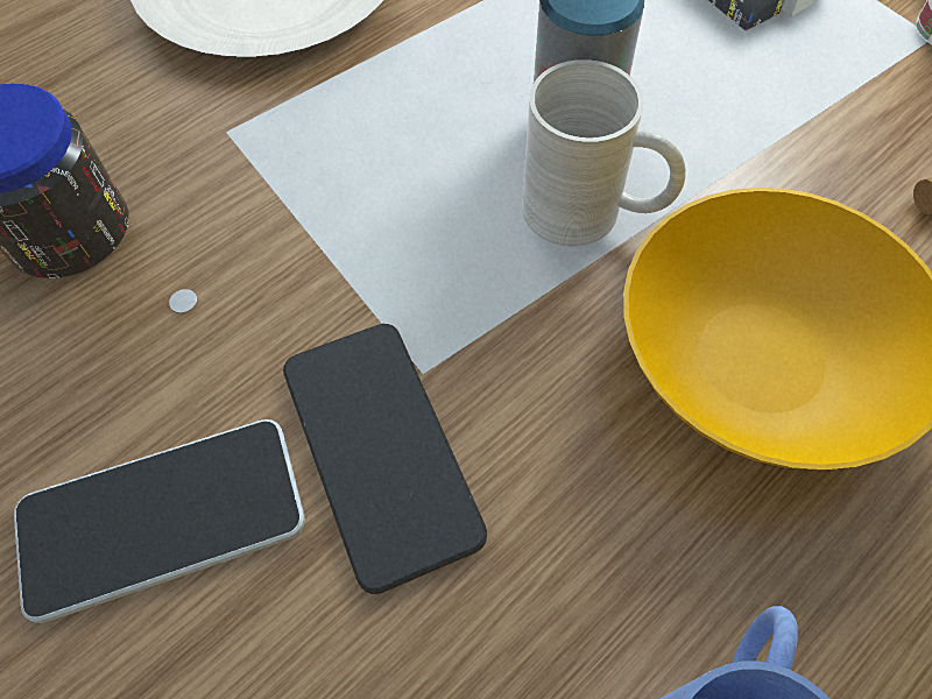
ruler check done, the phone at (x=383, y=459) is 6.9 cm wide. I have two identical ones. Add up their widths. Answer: 13.8 cm.
